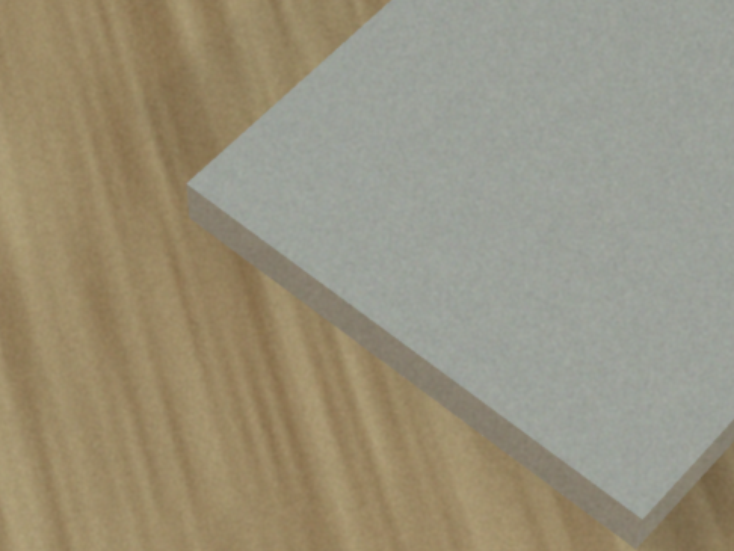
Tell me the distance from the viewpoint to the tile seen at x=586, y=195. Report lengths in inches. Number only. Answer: 13.7
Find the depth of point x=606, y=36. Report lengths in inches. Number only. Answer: 14.3
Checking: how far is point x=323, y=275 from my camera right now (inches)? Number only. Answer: 13.4
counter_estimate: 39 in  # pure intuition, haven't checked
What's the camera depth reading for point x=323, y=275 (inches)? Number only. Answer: 13.4
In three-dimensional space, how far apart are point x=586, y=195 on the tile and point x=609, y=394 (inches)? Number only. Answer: 1.3
